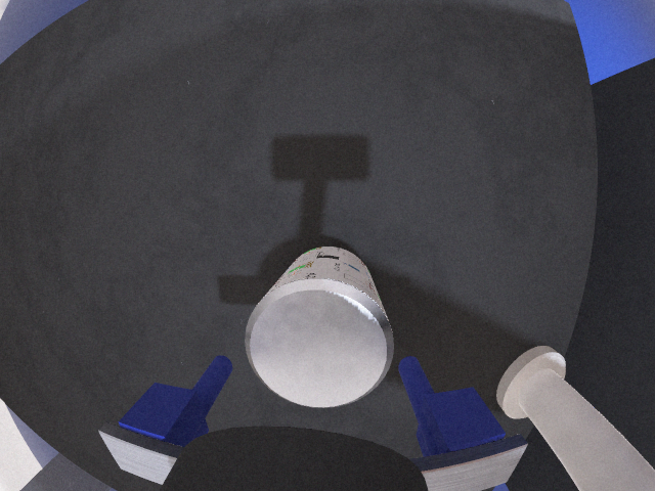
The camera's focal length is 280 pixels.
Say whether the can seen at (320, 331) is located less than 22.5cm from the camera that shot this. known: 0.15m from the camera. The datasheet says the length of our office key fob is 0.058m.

Yes.

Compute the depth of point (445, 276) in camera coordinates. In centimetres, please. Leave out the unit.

27.5

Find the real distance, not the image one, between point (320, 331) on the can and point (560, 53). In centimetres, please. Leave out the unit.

44.8

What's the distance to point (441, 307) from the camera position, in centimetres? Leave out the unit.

28

